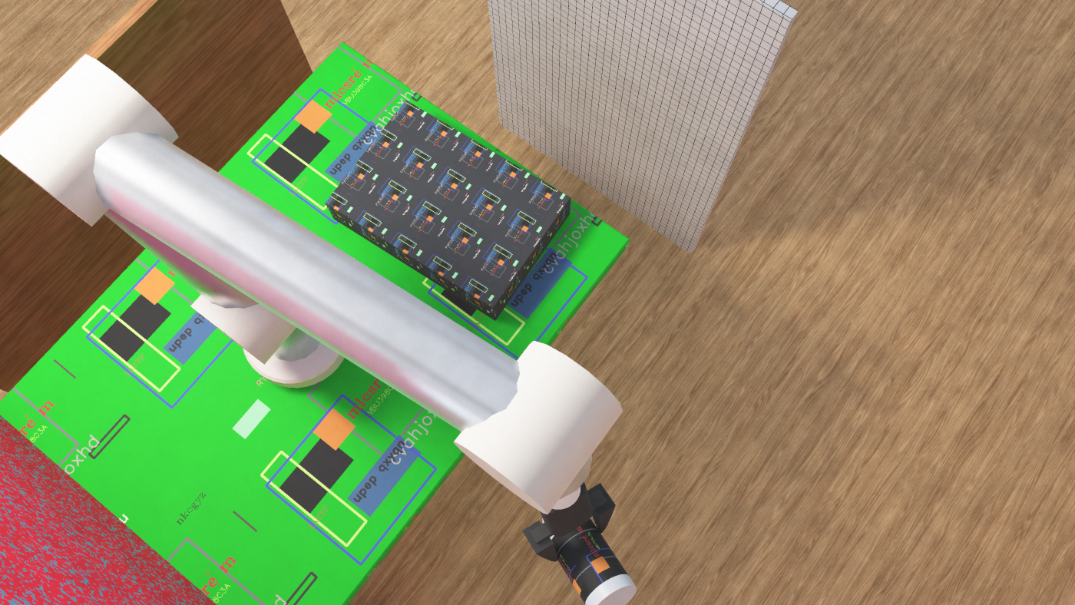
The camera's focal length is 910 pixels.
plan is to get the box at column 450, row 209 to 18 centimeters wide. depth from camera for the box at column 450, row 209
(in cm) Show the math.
Real size ≈ 20.1 cm
Edges: (410, 266), (485, 147)
Size in pixels = √((485 - 410)² + (266 - 147)²) = 141 px
Depth = focal length · real size / size in pixels = 910 · 20.1 / 141 = 129.7 cm
